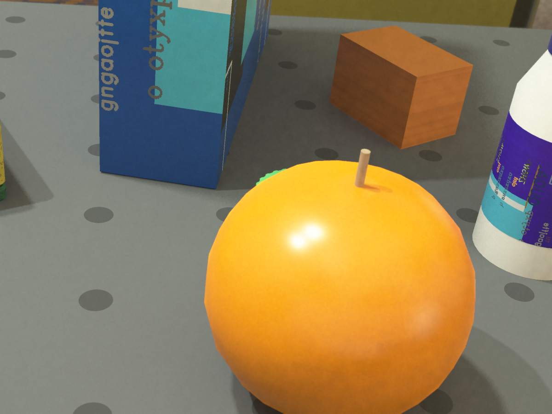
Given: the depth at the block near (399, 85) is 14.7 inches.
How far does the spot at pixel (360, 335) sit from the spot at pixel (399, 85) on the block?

It comes to 8.1 inches.

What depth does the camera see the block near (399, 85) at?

That's 14.7 inches.

